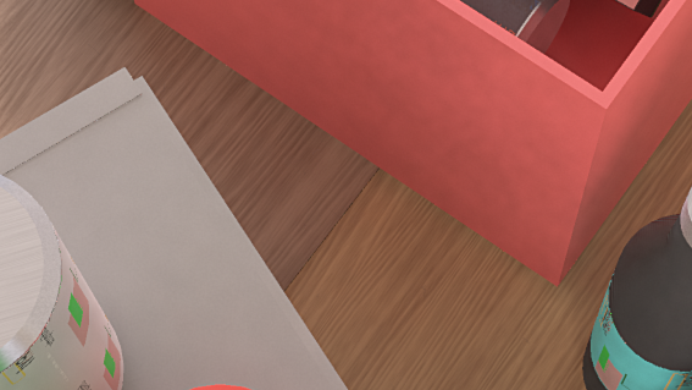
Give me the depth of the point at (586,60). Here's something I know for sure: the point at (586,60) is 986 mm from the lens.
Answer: 986 mm
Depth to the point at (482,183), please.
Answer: 884 mm
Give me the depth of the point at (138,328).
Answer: 680 mm
